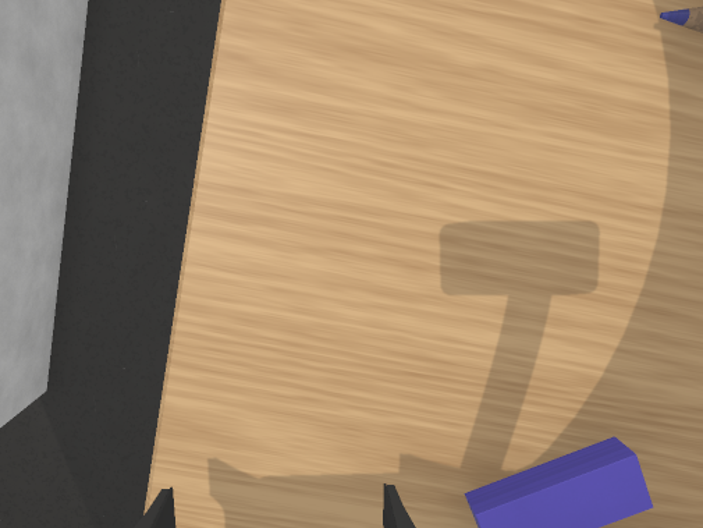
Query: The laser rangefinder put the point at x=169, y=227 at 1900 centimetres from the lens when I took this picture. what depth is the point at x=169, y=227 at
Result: 1900 centimetres can't be right. It looks like about 85 centimetres.
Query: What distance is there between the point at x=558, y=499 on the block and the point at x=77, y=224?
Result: Approx. 84 centimetres.
